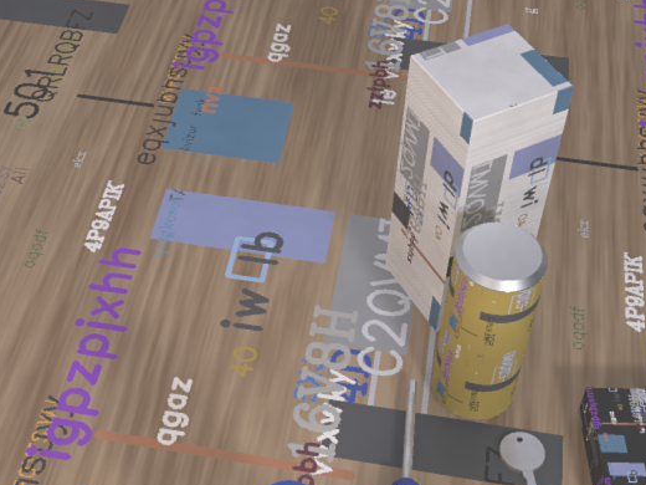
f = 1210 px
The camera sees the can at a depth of 69.5 cm.
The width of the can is 5.2 cm.
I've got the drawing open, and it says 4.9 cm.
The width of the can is 4.9 cm.
